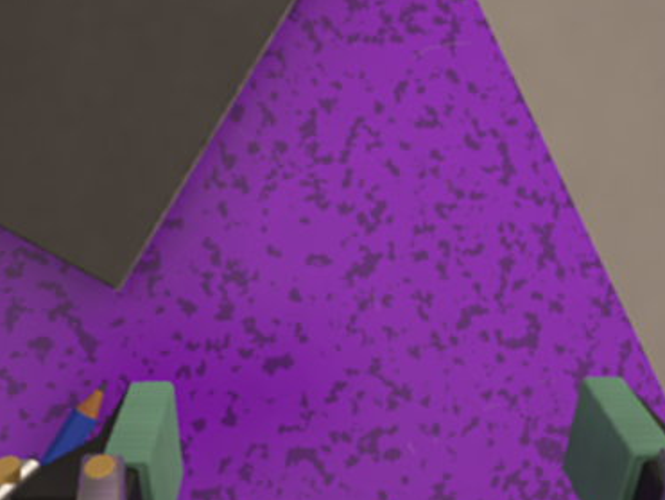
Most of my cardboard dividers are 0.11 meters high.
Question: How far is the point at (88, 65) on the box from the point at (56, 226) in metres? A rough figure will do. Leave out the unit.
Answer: 0.05

